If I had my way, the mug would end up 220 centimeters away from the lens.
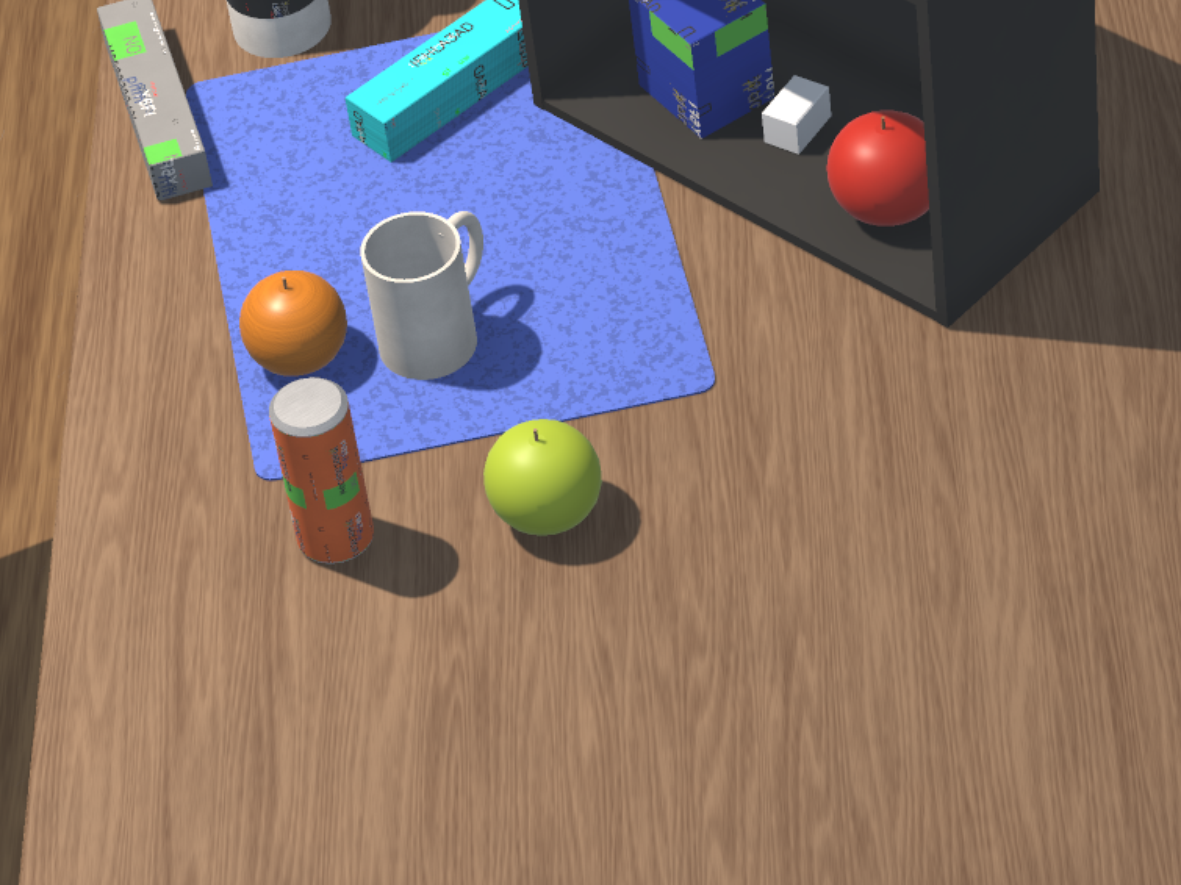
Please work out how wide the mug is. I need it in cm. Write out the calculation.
Distance ≈ 302.6 cm
Edge pixels: (368, 295), (468, 295)
Apparent size = 468 − 368 = 100 px
Focal length ≈ 4390 px
Physical size = distance × apparent size / focal length = 302.6 × 100 / 4390 = 6.9 cm
